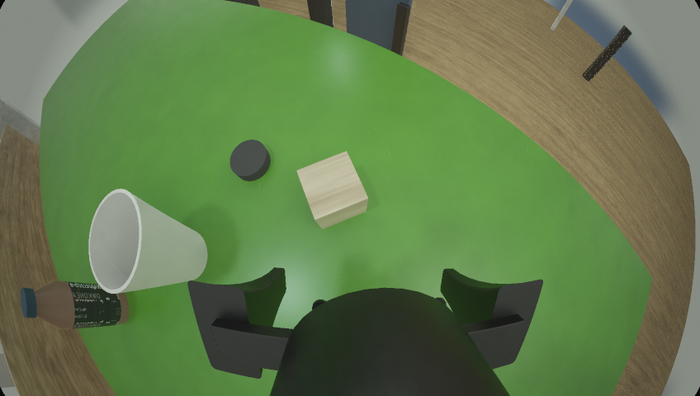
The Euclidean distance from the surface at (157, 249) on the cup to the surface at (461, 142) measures 30.9cm.
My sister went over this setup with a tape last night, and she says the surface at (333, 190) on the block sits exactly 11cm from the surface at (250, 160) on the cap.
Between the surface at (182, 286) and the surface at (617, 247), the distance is 61.4cm.
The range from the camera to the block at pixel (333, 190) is 20.6cm.
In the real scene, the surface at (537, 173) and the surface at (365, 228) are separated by 23.8cm, point to point.
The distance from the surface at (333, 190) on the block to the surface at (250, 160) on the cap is 11cm.
